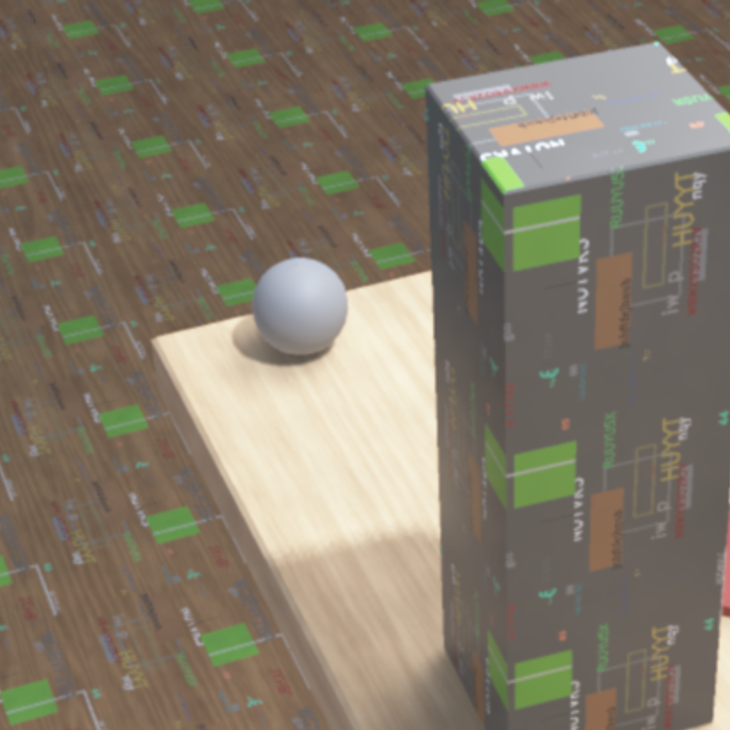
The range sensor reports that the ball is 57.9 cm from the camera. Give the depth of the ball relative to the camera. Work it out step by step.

Distance from the camera = 57.9 cm (given)
No estimate is needed, so the answer is 57.9 cm.
